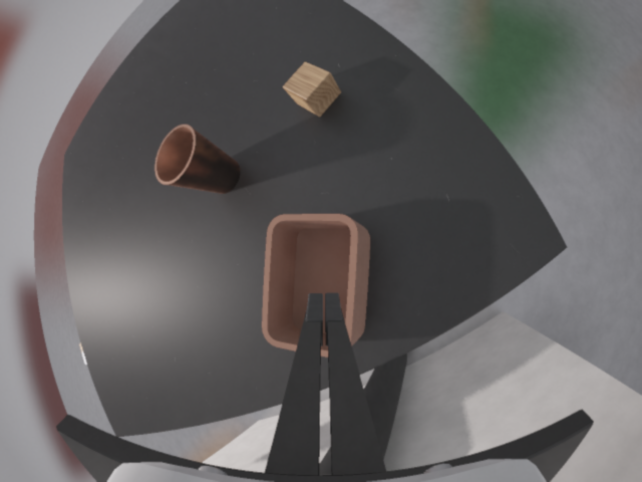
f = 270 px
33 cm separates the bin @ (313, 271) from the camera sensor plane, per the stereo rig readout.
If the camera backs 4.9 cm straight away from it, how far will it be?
37.9 cm
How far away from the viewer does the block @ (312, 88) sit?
30.4 cm
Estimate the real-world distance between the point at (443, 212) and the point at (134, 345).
62 cm
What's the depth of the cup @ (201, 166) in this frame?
30.4 cm
